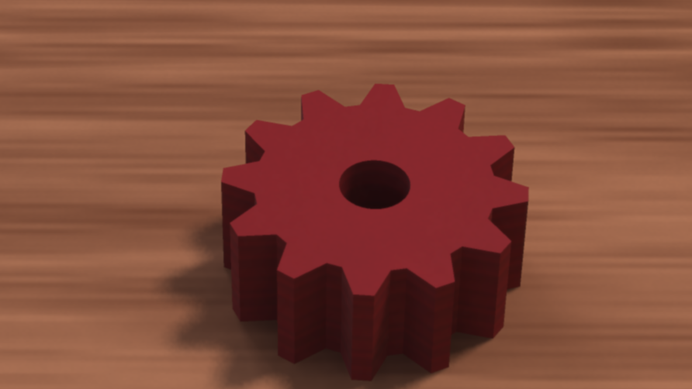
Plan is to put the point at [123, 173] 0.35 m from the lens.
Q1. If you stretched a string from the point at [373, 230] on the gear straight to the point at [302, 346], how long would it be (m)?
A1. 0.024 m

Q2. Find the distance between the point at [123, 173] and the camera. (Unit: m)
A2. 0.439 m

